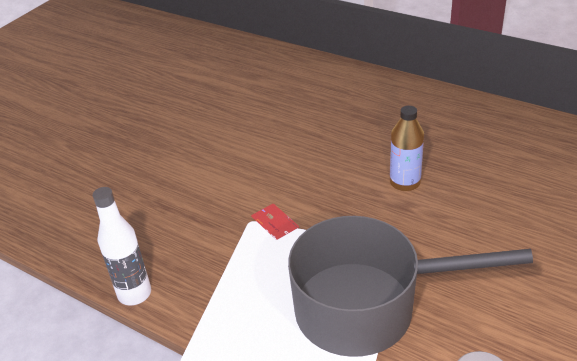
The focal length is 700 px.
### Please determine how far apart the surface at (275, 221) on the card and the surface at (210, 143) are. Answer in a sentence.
Taking depth into account, the surface at (275, 221) on the card and the surface at (210, 143) are 298mm apart.

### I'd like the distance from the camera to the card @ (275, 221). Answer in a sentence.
The card @ (275, 221) sits 1331mm from the camera.

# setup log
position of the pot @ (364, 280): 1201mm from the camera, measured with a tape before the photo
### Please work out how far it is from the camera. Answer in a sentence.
The camera sees the pot @ (364, 280) at a depth of 1201mm.

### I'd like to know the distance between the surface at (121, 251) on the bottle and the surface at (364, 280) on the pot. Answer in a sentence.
The Euclidean distance from the surface at (121, 251) on the bottle to the surface at (364, 280) on the pot measures 411mm.

